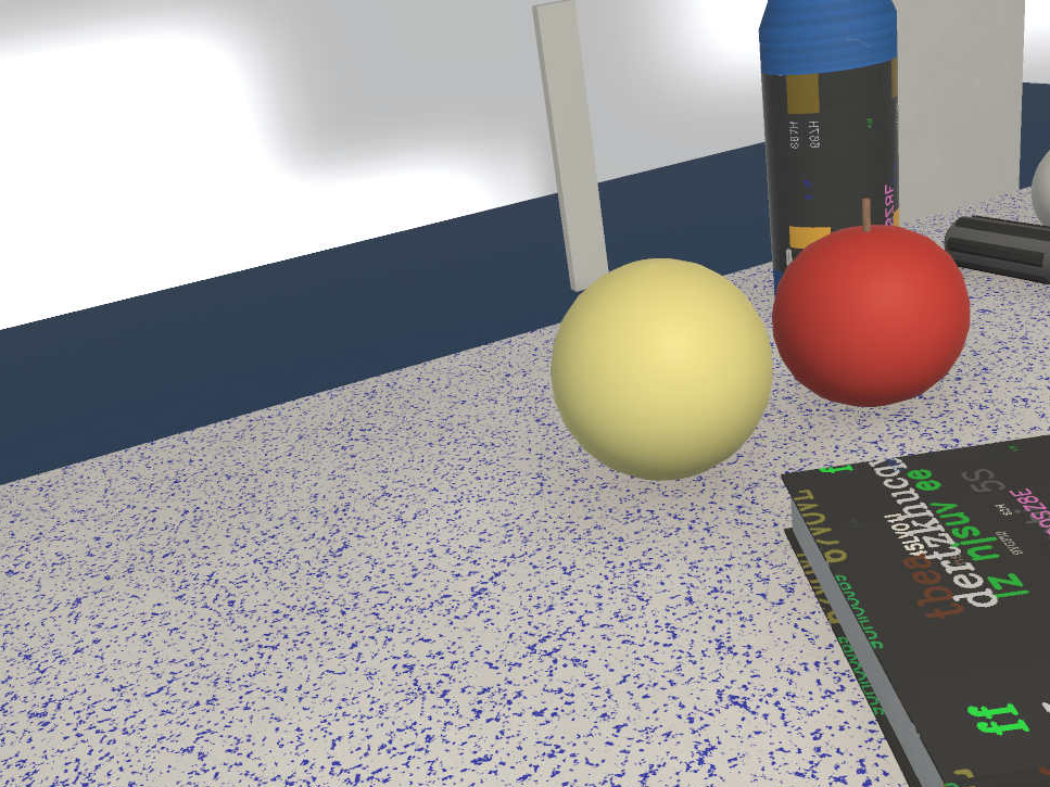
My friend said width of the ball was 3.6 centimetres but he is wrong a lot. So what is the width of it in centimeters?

In reality, the ball is 6.4 centimetres wide.

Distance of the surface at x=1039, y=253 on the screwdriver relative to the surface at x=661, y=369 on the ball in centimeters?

The surface at x=661, y=369 on the ball and the surface at x=1039, y=253 on the screwdriver are 22.1 centimetres apart.

